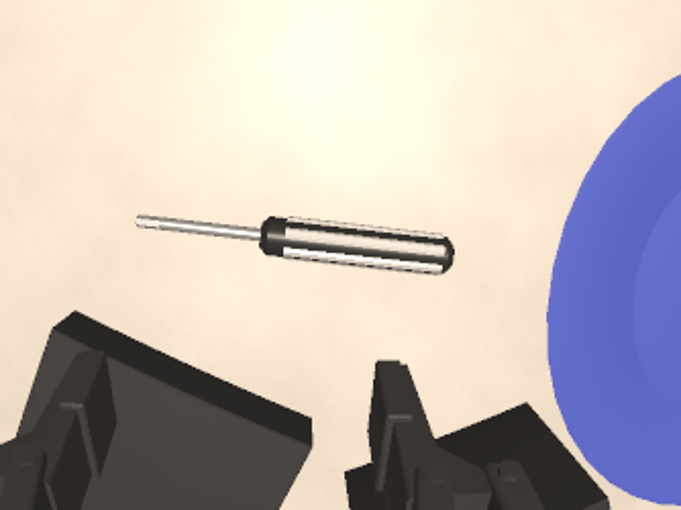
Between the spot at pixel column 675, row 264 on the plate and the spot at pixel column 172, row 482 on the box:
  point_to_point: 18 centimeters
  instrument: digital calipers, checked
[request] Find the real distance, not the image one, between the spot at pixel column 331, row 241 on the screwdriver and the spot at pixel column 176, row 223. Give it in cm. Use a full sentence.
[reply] The straight-line distance between the spot at pixel column 331, row 241 on the screwdriver and the spot at pixel column 176, row 223 is 4.6 centimeters.
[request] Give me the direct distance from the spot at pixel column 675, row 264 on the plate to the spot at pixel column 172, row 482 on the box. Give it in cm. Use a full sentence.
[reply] The vector from the spot at pixel column 675, row 264 on the plate to the spot at pixel column 172, row 482 on the box has a length of 18 centimeters.
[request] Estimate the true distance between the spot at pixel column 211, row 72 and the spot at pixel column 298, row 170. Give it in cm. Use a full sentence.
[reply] The vector from the spot at pixel column 211, row 72 to the spot at pixel column 298, row 170 has a length of 4 centimeters.
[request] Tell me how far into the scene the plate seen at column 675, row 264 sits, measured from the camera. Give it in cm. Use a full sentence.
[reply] Seen from the camera, the plate seen at column 675, row 264 lies at a depth of 20.2 centimeters.
